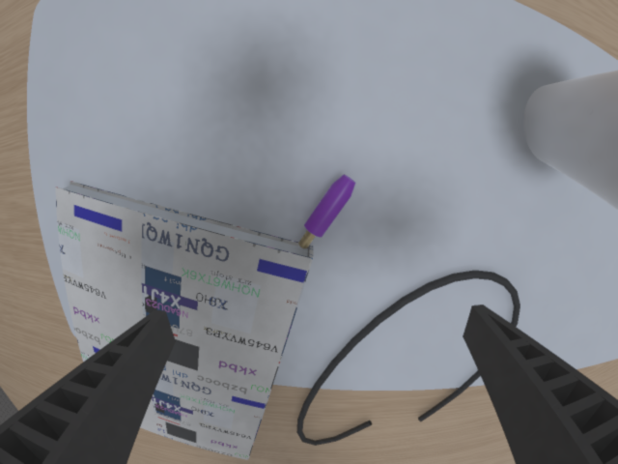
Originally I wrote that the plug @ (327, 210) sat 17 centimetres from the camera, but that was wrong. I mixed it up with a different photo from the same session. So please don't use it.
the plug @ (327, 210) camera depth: 15 centimetres
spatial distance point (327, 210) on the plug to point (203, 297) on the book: 9 centimetres
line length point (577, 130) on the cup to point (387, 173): 10 centimetres
